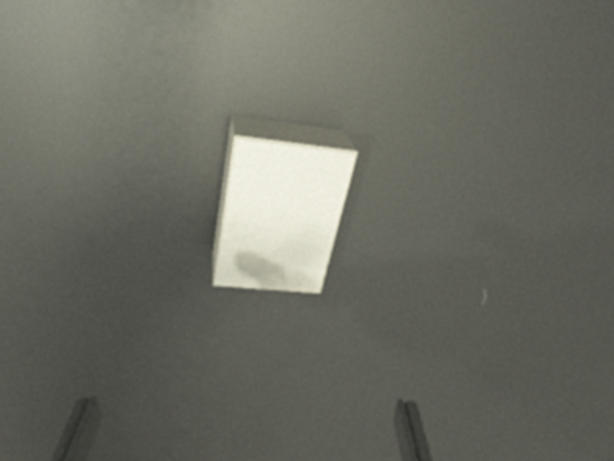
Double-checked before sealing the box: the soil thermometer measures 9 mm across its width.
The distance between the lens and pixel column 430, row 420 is 374 mm.
